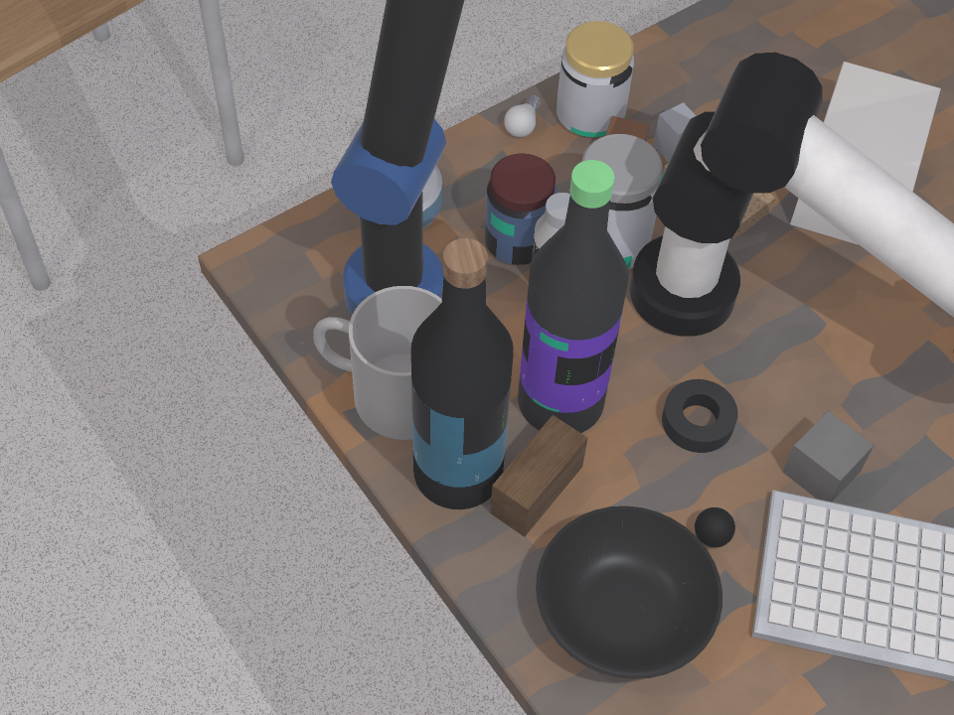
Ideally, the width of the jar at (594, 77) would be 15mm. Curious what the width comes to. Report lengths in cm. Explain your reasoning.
Depth ≈ 138.9 cm
Endpoints: (559, 74), (630, 83)
Span in pixels = √((630 − 559)² + (83 − 74)²) = 72 px
Focal length ≈ 1460 px
Actual span = depth × span in pixels ÷ focal length = 138.9 × 72 ÷ 1460 = 6.8 cm
